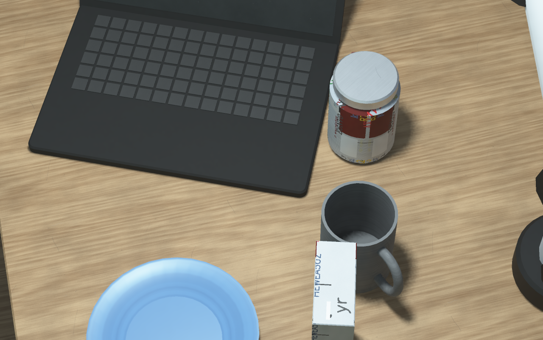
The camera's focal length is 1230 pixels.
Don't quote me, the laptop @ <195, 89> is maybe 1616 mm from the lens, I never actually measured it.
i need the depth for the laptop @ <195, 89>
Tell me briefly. That's 1409 mm.
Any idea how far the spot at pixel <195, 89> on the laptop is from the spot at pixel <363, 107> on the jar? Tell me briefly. Straight line: 226 mm.
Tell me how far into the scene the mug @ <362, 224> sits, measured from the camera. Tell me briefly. I'd estimate 1303 mm.
